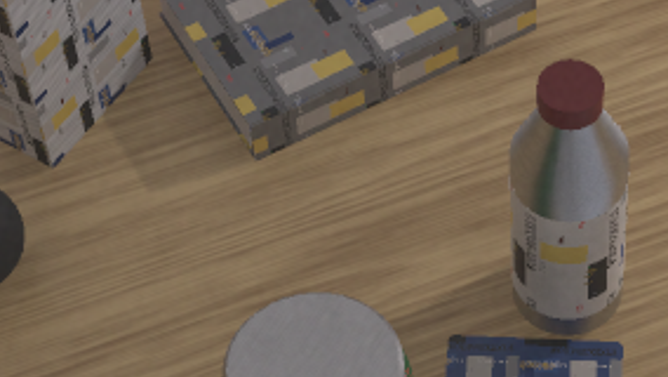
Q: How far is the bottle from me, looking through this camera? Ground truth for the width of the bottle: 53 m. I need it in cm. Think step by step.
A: 53 m can't be right, so I'll go by the picture.
True size ≈ 5.3 cm
Opposite edges: (511, 196), (626, 196)
Size in the image = 626 − 511 = 115 px
Focal length ≈ 2290 px
Distance = focal length × true size / size in the image = 2290 × 5.3 / 115 = 105.5 cm
